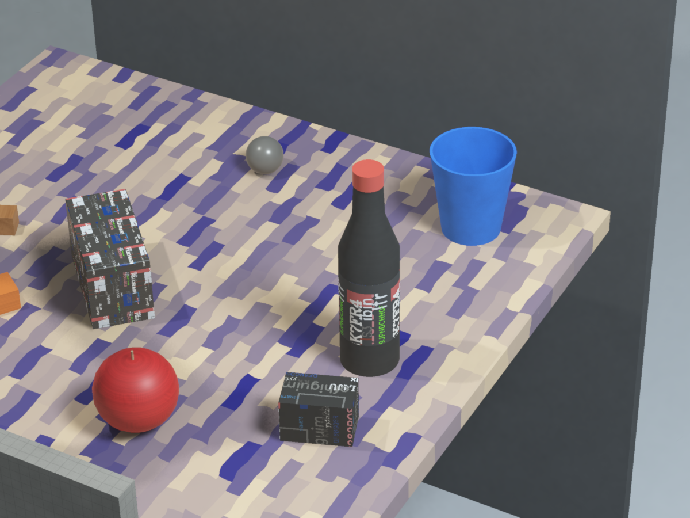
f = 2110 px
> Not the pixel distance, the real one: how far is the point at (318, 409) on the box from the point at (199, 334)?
0.21 m.
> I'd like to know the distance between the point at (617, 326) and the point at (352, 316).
0.58 m.
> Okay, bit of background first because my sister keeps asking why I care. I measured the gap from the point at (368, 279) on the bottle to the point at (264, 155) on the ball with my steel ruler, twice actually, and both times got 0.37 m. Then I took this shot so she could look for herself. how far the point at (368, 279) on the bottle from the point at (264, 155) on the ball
0.37 m.
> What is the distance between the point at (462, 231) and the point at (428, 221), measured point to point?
0.06 m.
